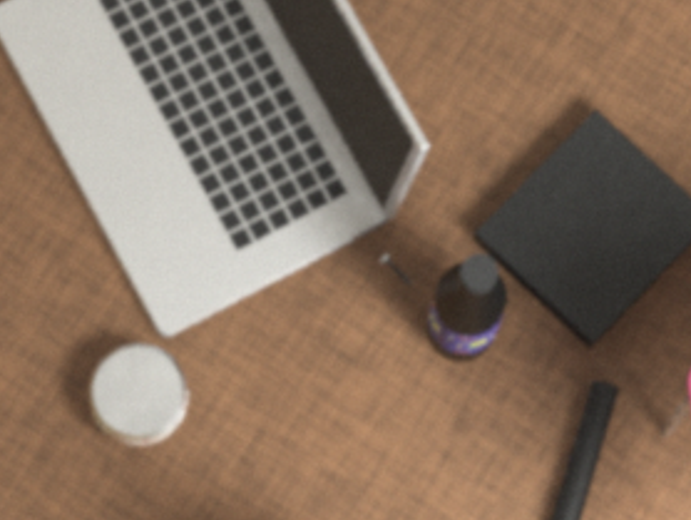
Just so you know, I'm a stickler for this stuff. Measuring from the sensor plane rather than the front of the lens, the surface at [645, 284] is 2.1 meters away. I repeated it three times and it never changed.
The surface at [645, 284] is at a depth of 2.1 meters.
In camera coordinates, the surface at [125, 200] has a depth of 2.12 meters.
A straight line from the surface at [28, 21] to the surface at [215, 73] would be 0.13 meters long.
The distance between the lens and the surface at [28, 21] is 2.14 meters.
